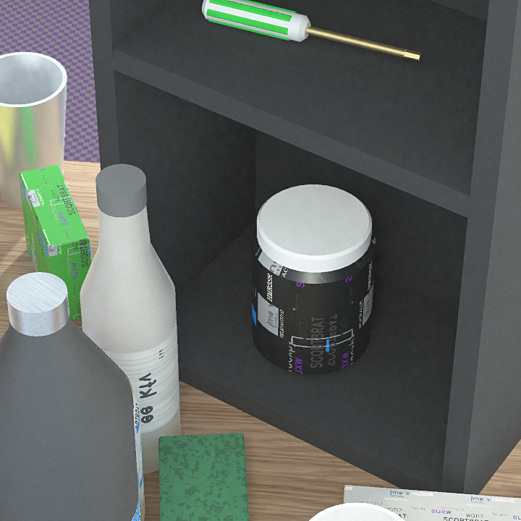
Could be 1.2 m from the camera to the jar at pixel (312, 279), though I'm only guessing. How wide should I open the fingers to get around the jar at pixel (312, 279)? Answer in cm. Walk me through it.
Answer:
Distance from the camera ≈ 128.4 cm
Edges: (252, 279), (373, 279)
Apparent span = 373 − 252 = 121 px
Focal length ≈ 1890 px
Real span = distance from the camera × apparent span / focal length = 128.4 × 121 / 1890 = 8.2 cm
